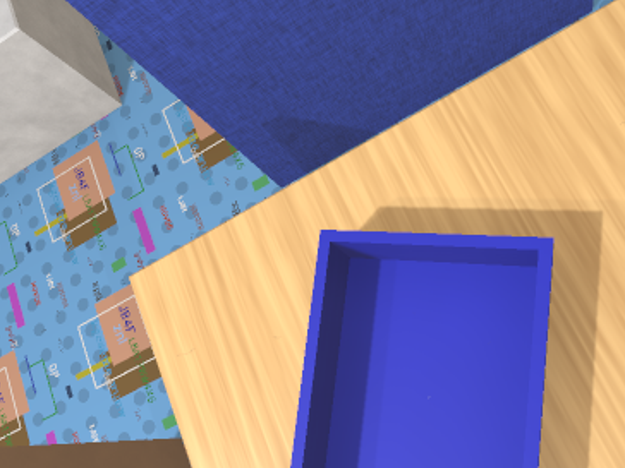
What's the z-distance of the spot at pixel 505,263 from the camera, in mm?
371 mm
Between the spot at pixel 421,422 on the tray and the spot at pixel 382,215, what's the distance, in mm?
129 mm
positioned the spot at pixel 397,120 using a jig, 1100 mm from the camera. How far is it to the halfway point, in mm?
550 mm
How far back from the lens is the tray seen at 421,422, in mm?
356 mm
